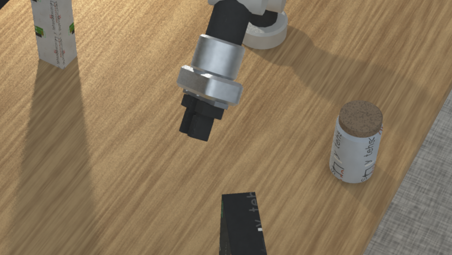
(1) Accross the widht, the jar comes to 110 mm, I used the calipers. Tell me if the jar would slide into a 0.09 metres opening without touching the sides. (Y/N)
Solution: N
